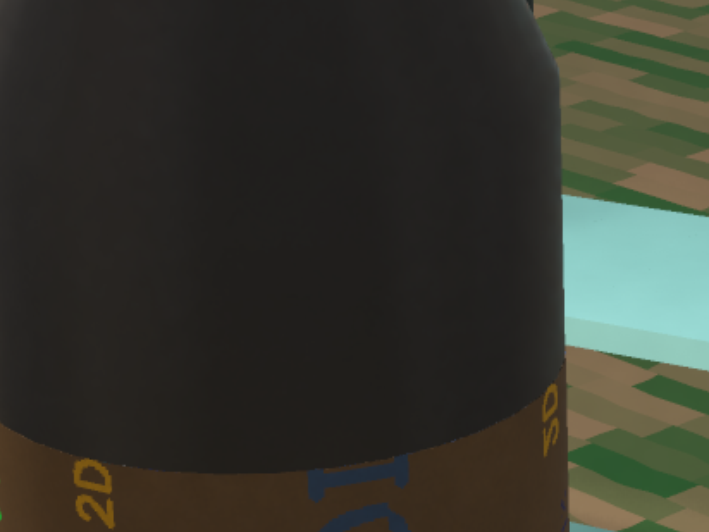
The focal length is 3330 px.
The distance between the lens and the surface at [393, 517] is 39.7 centimetres.
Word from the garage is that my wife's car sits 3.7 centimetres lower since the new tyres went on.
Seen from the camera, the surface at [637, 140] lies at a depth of 372.4 centimetres.
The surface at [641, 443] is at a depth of 292.8 centimetres.
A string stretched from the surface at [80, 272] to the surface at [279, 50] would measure 3.6 centimetres.
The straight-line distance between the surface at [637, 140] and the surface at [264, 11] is 336.1 centimetres.
